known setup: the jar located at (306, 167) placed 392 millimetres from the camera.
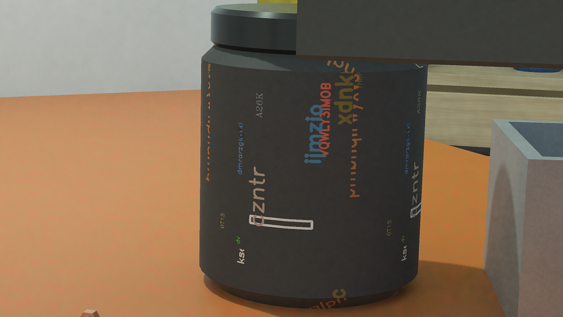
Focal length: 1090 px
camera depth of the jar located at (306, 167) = 392 millimetres
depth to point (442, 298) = 424 millimetres
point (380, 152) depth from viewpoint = 398 millimetres
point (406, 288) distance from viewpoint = 436 millimetres
